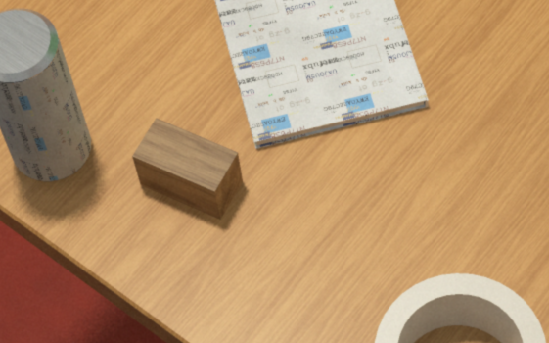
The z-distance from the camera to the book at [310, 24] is 1.172 metres.
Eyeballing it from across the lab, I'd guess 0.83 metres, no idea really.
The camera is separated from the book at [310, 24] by 1.172 metres.
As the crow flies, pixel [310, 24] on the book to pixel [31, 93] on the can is 0.225 metres.
